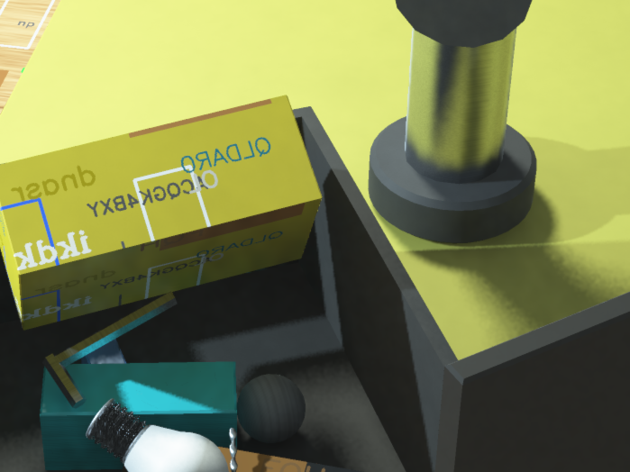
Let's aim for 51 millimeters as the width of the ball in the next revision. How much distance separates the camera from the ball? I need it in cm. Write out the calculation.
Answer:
True size ≈ 3.9 cm
Opposite edges: (237, 408), (305, 408)
Size in pixels = 305 - 237 = 68 px
Focal length ≈ 1840 px
Distance = focal length × true size / size in pixels = 1840 × 3.9 / 68 = 105.5 cm
